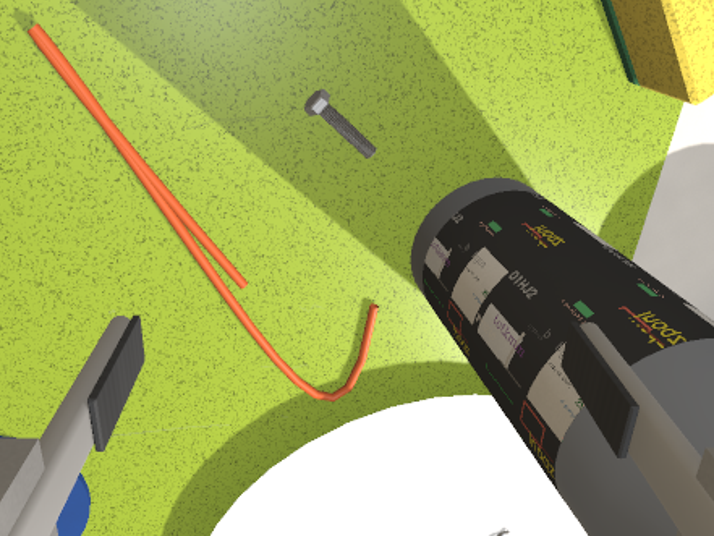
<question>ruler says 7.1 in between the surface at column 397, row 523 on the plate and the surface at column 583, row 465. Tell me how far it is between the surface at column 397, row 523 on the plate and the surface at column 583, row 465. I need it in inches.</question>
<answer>7.1</answer>
